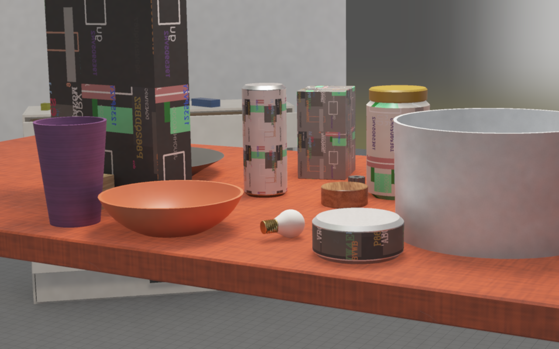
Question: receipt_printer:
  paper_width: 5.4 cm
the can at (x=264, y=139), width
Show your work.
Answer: Distance ≈ 116.9 cm
Edges: (243, 140), (286, 139)
Apparent size = sqrt((286 - 243)^2 + (140 - 139)^2) = 43 px
Focal length ≈ 980 px
Real size = distance * apparent size / focal length = 116.9 * 43 / 980 = 5.1 cm
